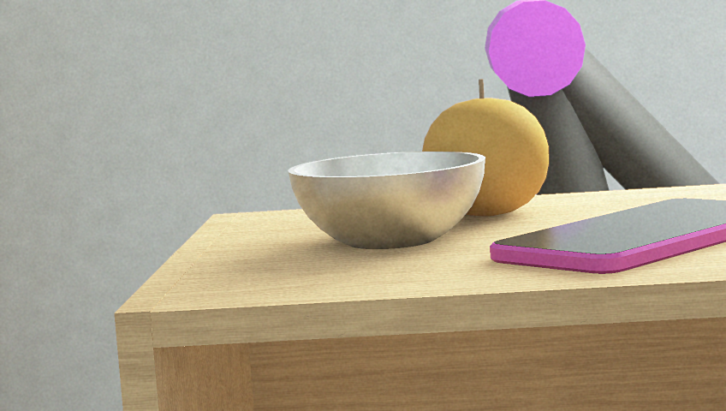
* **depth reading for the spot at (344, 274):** 66.1 cm.
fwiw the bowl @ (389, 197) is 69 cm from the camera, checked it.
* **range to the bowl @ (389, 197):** 69 cm.
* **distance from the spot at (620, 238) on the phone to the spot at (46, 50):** 365.8 cm.
